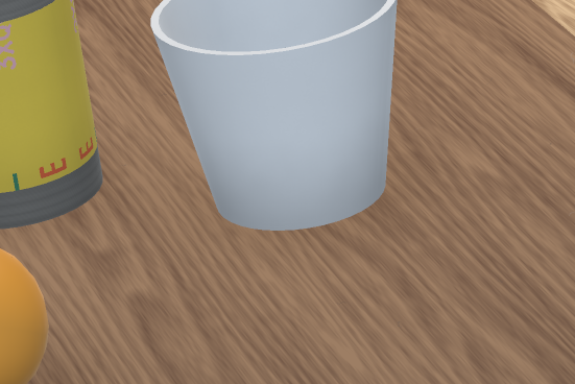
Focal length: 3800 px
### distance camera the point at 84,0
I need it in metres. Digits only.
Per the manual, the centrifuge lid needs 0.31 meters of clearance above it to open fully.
1.64

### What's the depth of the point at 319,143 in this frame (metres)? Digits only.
1.38

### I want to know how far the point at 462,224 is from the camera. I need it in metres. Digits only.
1.38

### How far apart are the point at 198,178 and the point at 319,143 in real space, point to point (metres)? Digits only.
0.09

